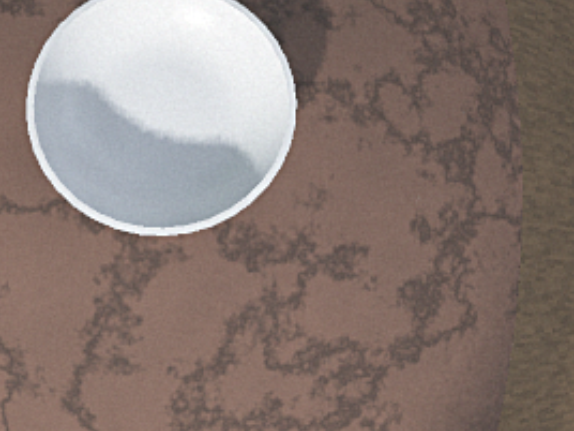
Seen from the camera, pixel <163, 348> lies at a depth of 0.2 m.
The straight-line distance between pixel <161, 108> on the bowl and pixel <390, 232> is 0.12 m.
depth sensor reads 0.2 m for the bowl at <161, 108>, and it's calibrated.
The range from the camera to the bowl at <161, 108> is 0.2 m.
